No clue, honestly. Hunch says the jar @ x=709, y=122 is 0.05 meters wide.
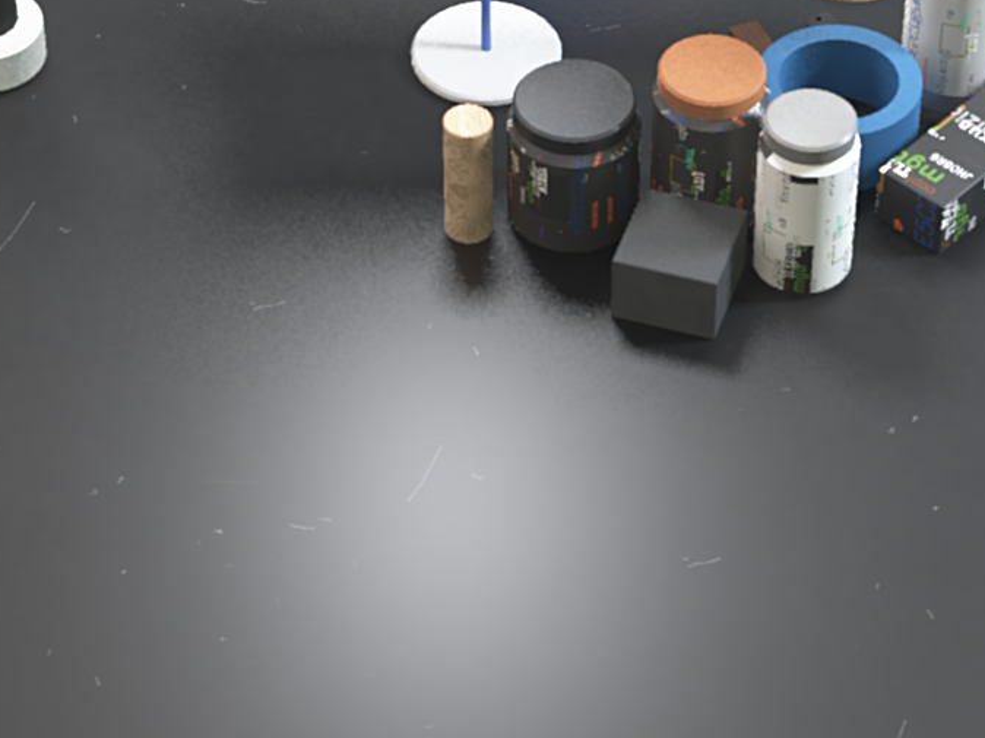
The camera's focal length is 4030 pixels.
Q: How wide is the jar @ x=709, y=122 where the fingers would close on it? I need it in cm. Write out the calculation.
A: Distance: about 242.3 cm
Endpoints: (652, 125), (758, 137)
Span in pixels = sqrt((758 - 652)^2 + (137 - 125)^2) = 107 px
Real span = distance * span in pixels / focal length = 242.3 * 107 / 4030 = 6.4 cm
